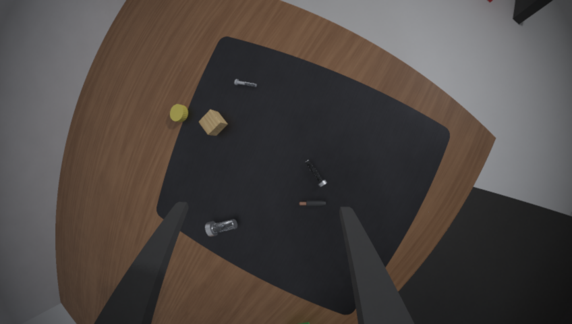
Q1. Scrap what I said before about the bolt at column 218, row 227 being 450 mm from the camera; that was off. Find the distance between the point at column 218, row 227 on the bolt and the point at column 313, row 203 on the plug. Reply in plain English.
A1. Estimated: 154 mm.

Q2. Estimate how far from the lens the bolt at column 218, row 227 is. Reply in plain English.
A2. Somewhere near 344 mm.

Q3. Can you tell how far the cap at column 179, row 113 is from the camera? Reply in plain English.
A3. About 353 mm.

